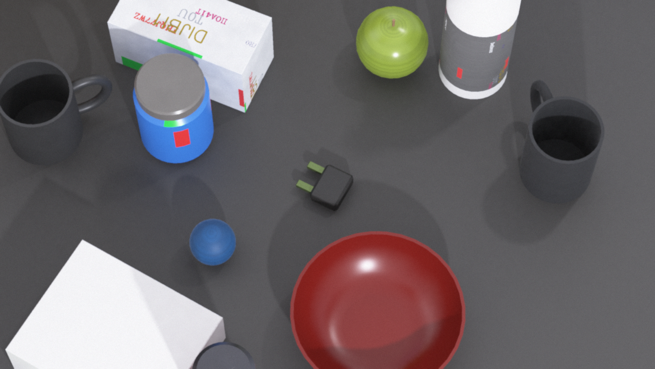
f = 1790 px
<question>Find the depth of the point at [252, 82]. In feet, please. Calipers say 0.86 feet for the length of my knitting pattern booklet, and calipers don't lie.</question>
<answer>5.6</answer>
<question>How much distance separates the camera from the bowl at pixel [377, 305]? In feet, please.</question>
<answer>5.4</answer>
